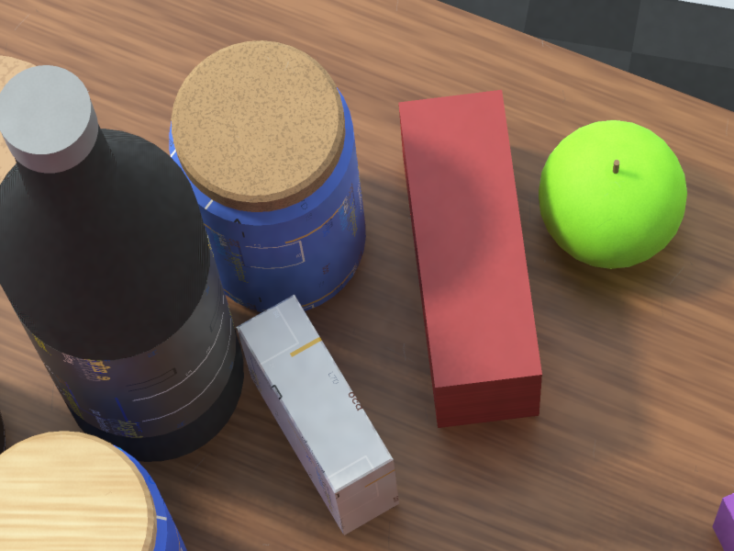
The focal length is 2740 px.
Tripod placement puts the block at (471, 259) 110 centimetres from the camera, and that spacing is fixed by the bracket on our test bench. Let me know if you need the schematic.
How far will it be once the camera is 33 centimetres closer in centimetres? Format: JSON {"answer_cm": 77}
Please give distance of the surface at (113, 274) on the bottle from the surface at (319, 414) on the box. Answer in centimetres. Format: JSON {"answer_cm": 15.2}
